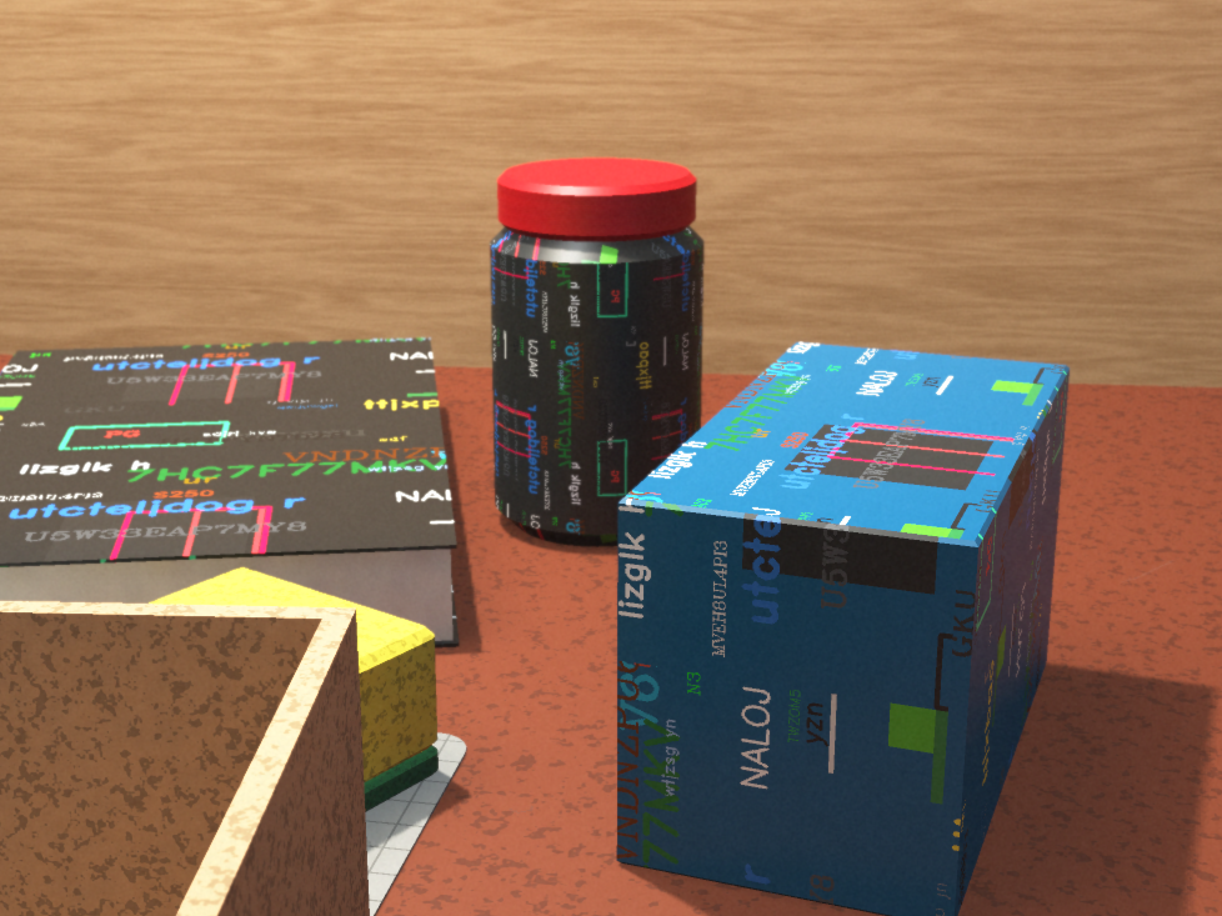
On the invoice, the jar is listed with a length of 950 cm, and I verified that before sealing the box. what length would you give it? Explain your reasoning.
950 cm can't be right, so I'll go by the picture.
Depth: about 51.7 cm
Endpoints: (597, 159), (597, 546)
Size in the image = 546 - 159 = 387 px
Focal length: about 1820 px
True size = depth * size in the image / focal length = 51.7 * 387 / 1820 = 11.0 cm
